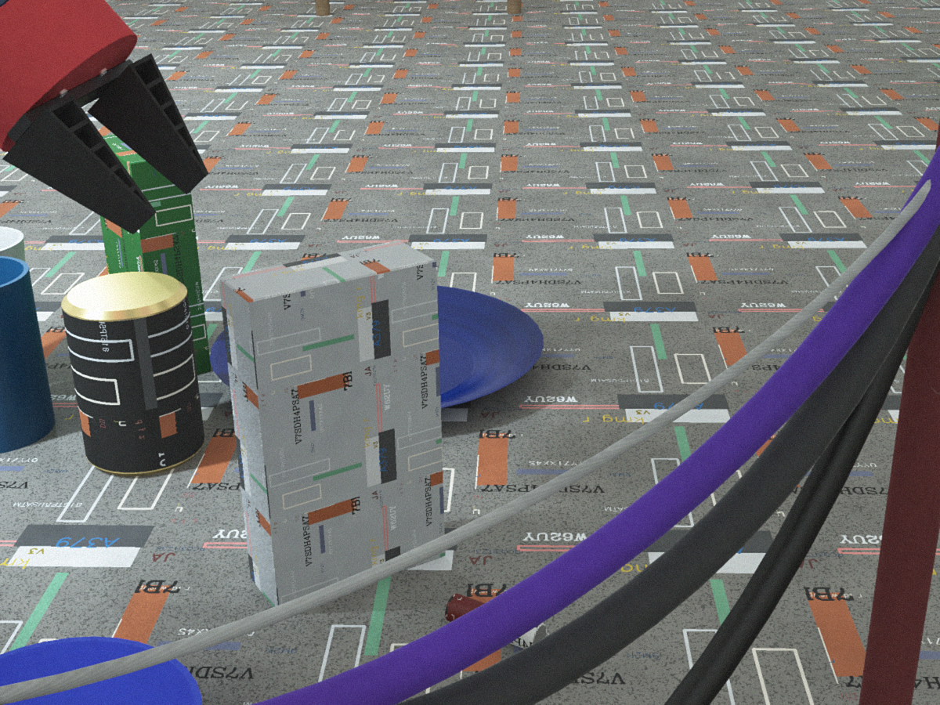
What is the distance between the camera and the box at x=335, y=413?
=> Its depth is about 602 millimeters.
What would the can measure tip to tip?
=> Around 126 millimeters, longest side.
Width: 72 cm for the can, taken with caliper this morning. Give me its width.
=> 72 cm can't be right. It looks like about 72 millimeters.
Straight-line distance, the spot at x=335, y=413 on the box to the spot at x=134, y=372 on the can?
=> It's about 184 millimeters.
